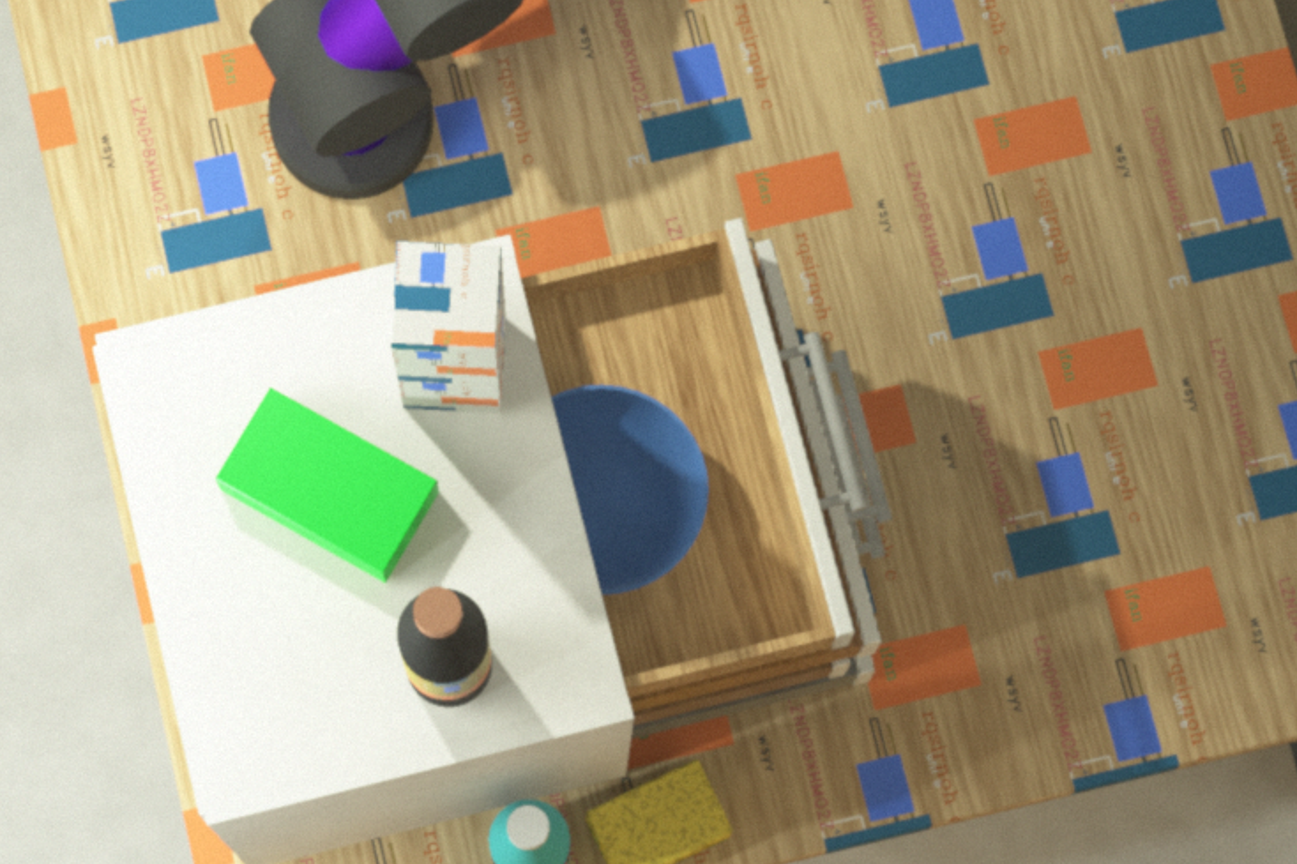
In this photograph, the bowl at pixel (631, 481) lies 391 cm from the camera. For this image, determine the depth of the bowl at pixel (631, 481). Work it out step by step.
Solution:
Depth = 391.0 cm (your figure)
There's nothing to calculate: the depth is 391.0 cm.
